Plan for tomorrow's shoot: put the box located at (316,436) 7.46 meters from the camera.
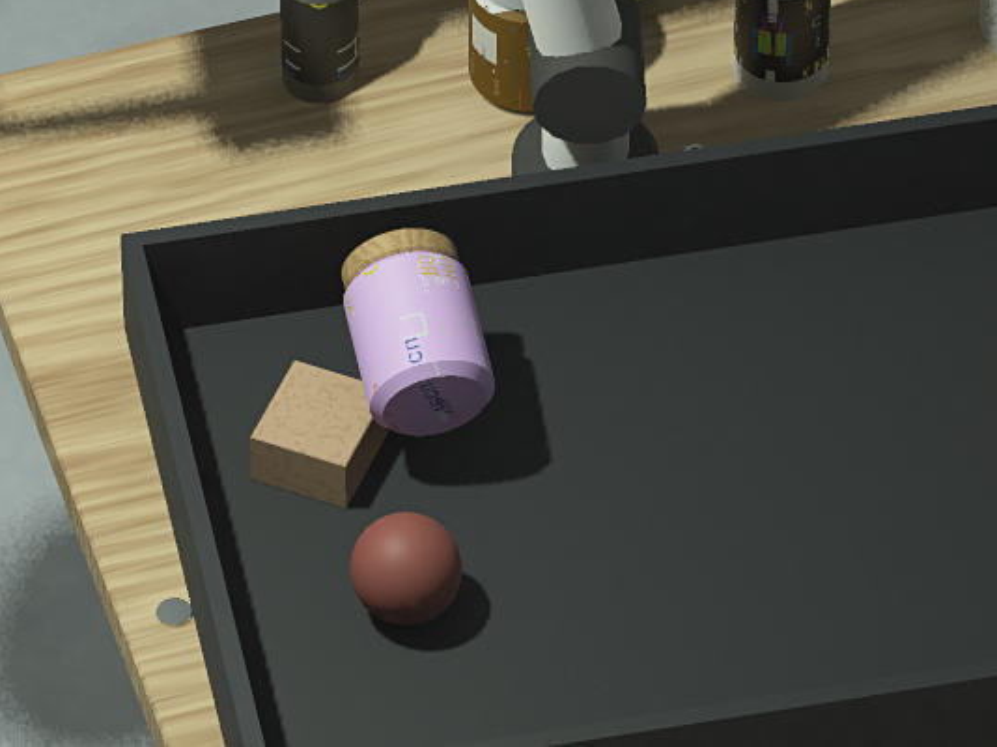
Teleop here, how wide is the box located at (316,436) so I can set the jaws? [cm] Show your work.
Depth: about 459.3 cm
Endpoints: (267, 408), (368, 464)
Span in pixels = sqrt((368 - 267)^2 + (464 - 408)^2) = 115 px
Focal length: about 8520 px
Actual span = depth * span in pixels / focal length = 459.3 * 115 / 8520 = 6.2 cm
